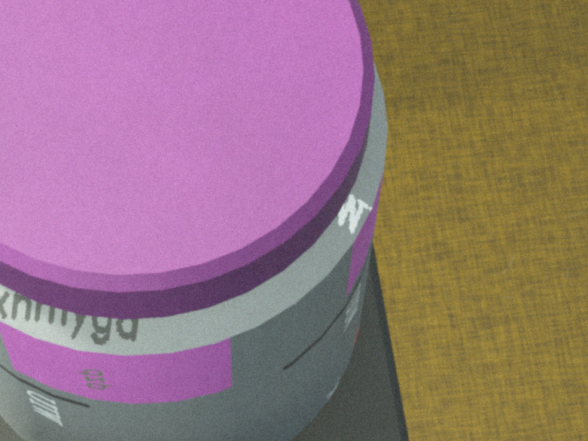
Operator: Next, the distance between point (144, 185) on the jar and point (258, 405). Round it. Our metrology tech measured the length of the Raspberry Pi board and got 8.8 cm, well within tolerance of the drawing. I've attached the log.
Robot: 6 cm
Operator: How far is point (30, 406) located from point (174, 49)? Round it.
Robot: 8 cm
